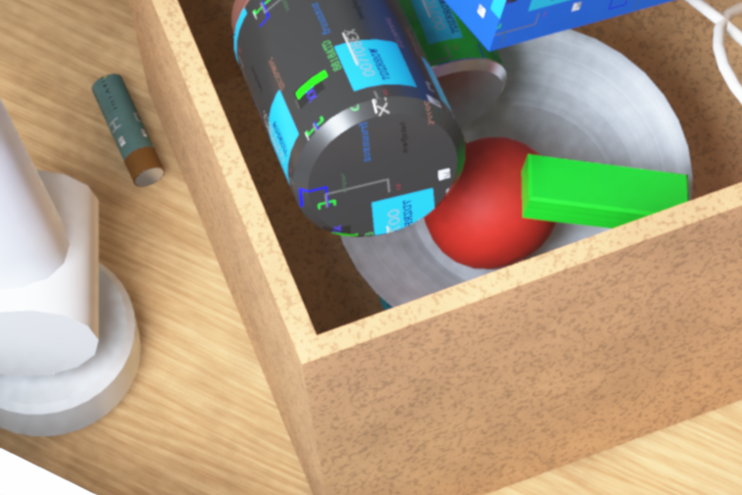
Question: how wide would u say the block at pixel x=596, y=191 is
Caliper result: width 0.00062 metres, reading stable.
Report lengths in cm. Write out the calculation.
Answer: 0.00062 metres can't be right, so I'll go by the picture.
Distance: about 235.1 cm
Edges: (600, 227), (607, 165)
Span in pixels = sqrt((607 - 600)^2 + (227 - 165)^2) = 62 px
Focal length: about 4580 px
Real span = distance * span in pixels / focal length = 235.1 * 62 / 4580 = 3.2 cm
